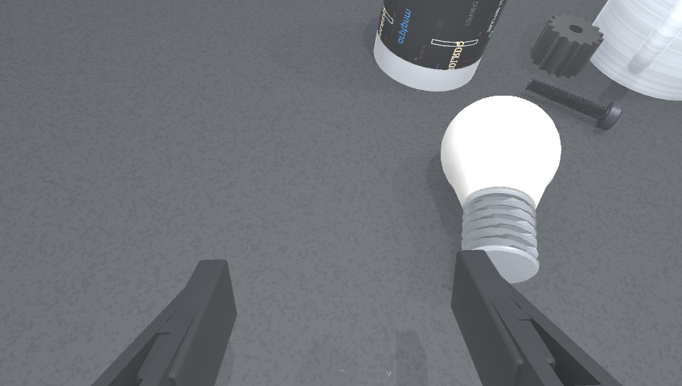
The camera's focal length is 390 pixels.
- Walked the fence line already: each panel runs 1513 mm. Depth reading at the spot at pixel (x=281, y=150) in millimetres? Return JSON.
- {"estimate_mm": 187}
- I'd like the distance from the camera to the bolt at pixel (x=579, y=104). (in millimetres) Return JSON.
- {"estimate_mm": 214}
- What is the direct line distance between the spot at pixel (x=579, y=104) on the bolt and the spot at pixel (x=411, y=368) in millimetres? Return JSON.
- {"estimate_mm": 172}
